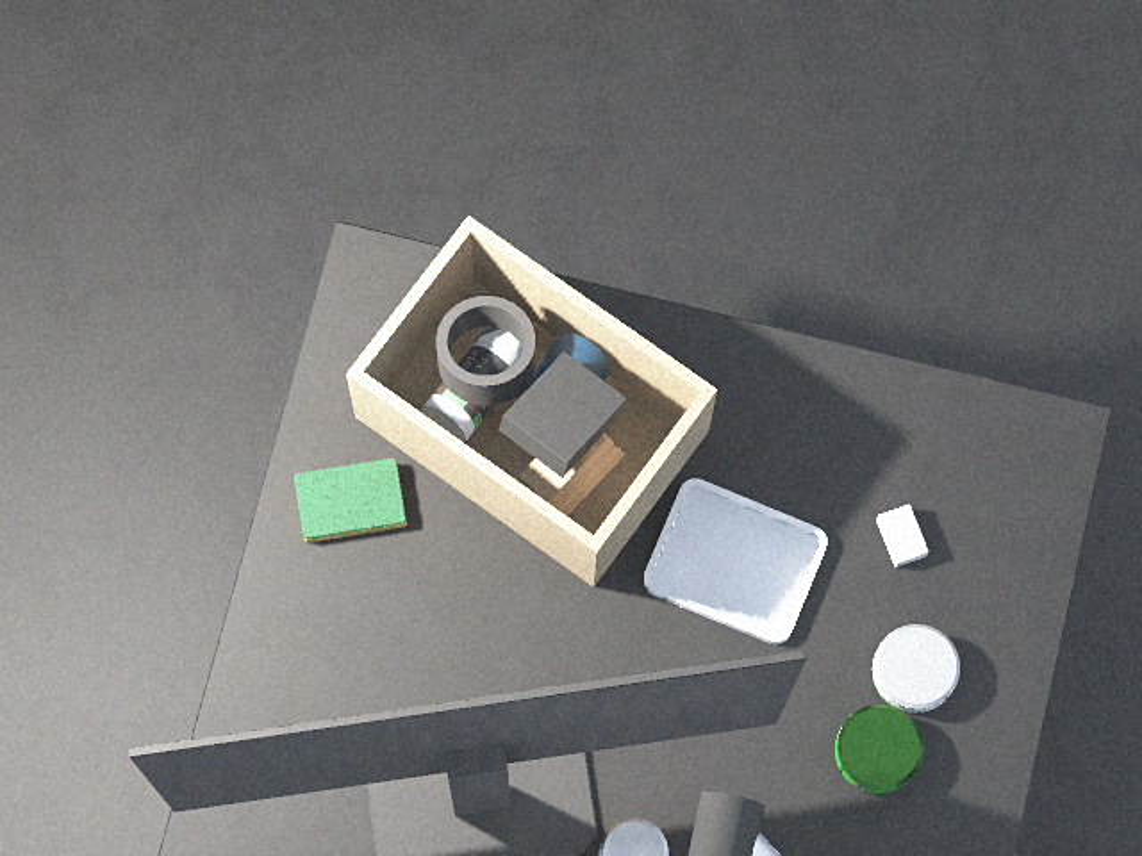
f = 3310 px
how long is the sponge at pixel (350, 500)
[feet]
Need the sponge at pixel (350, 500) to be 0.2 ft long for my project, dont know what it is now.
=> 0.3
